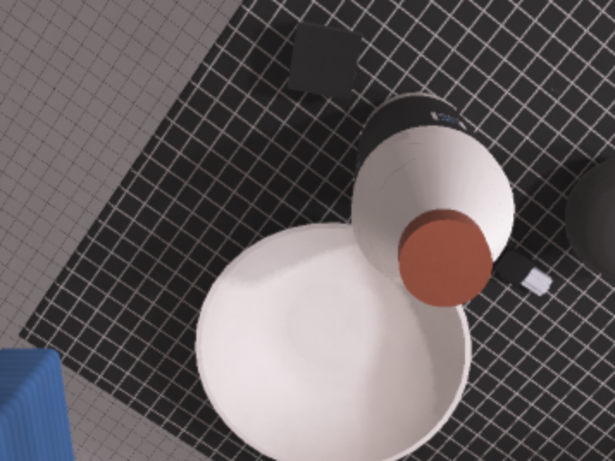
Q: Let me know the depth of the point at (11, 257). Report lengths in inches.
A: 50.4
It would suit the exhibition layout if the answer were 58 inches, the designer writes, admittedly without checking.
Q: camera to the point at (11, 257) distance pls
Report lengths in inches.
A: 50.4
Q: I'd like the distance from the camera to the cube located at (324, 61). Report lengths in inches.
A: 15
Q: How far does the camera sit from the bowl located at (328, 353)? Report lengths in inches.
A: 18.1
